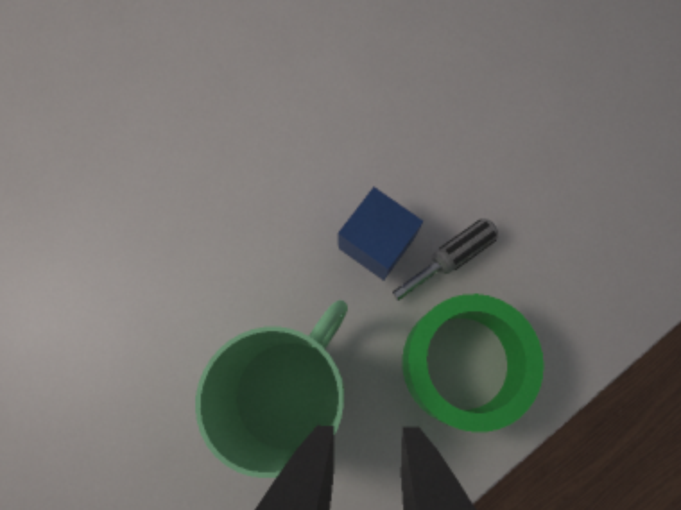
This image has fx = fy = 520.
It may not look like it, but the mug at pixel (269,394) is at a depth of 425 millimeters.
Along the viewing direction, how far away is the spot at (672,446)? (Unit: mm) about 1264 millimeters
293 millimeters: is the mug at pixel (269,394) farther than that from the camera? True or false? true
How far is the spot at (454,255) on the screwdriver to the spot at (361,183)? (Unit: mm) about 108 millimeters
